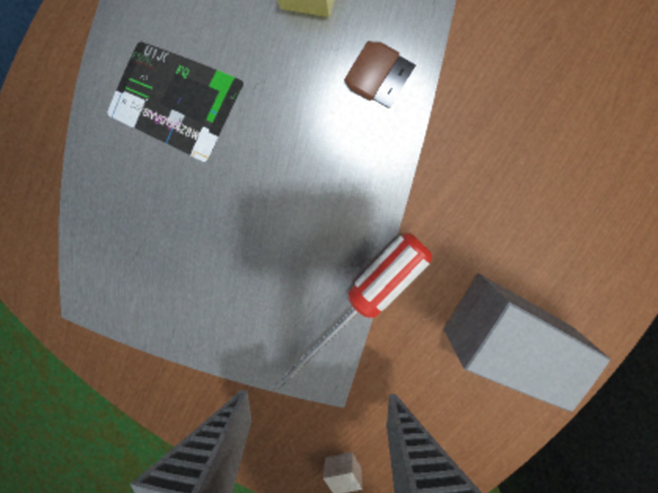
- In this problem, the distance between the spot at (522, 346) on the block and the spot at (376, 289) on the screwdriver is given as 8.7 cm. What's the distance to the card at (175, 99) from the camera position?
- Roughly 19.6 cm.
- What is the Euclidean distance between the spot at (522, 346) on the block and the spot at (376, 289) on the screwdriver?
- 8.7 cm.
